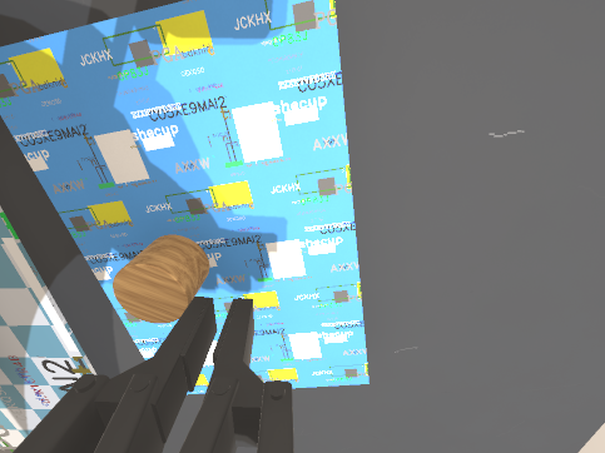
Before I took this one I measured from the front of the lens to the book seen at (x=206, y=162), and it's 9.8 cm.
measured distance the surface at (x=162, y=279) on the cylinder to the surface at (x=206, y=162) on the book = 4.6 cm
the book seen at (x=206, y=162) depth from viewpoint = 9.8 cm
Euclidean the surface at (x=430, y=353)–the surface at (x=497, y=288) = 5.7 cm
